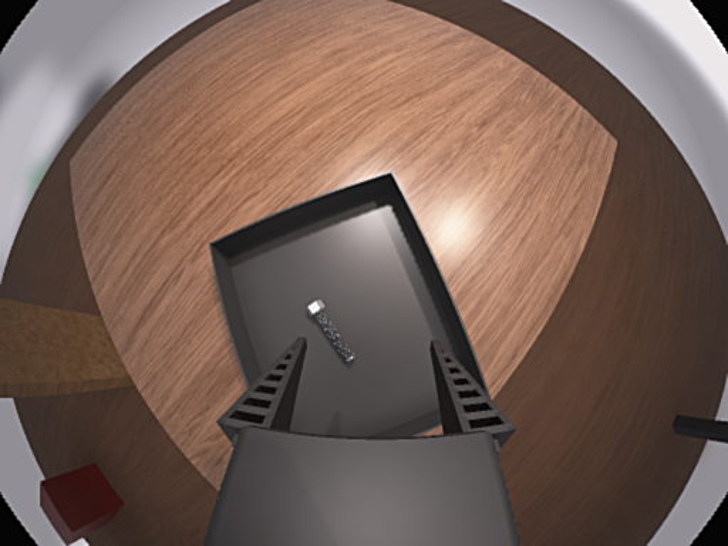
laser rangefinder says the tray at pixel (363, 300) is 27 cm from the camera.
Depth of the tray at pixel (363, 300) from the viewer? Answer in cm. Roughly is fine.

27 cm.

